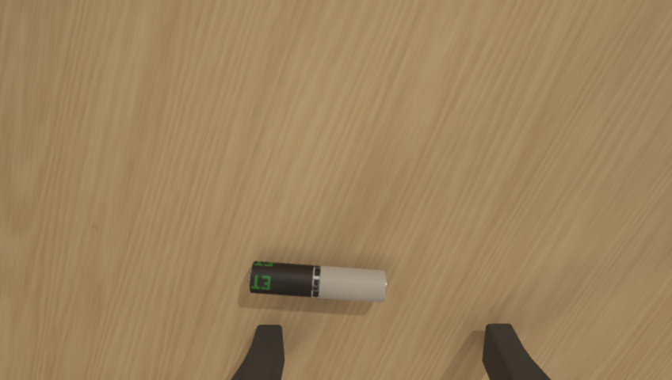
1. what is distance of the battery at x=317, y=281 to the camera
It's roughly 13.7 cm from the lens.
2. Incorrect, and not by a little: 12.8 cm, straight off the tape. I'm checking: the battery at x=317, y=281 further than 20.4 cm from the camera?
No
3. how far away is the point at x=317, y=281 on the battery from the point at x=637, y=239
I get 10.1 cm.
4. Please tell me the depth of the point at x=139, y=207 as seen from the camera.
12.9 cm.
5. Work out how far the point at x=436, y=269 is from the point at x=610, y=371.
7.7 cm
